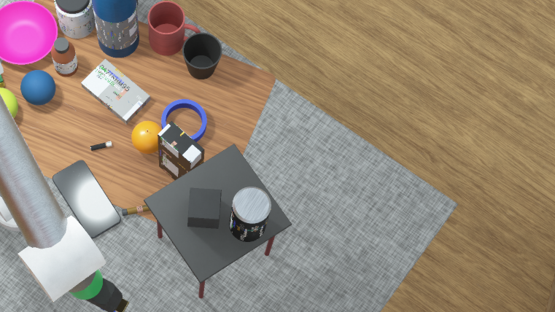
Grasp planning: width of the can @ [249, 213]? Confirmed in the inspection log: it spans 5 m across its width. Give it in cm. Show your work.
5 m can't be right, so I'll go by the picture.
Depth: about 175.2 cm
Edge pixels: (231, 209), (267, 218)
Span in pixels = sqrt((267 - 231)^2 + (218 - 209)^2) = 37 px
Focal length: about 1040 px
True span = depth * span in pixels / focal length = 175.2 * 37 / 1040 = 6.2 cm
